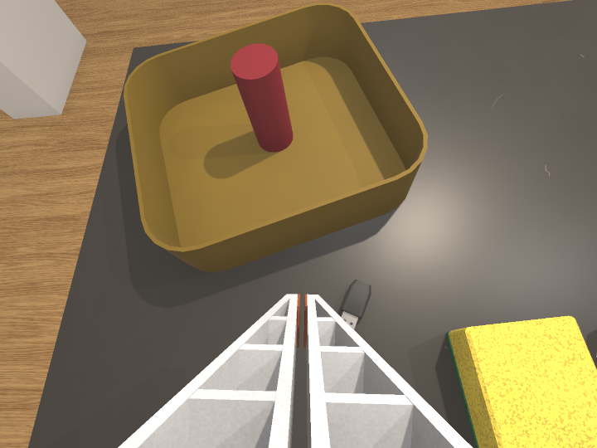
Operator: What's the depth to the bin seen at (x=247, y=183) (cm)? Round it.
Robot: roughly 30 centimeters
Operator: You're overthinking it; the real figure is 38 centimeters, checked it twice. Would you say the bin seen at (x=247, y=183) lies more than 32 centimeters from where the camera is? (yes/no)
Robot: yes
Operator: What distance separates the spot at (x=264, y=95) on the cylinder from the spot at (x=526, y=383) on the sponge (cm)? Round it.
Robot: roughly 32 centimeters
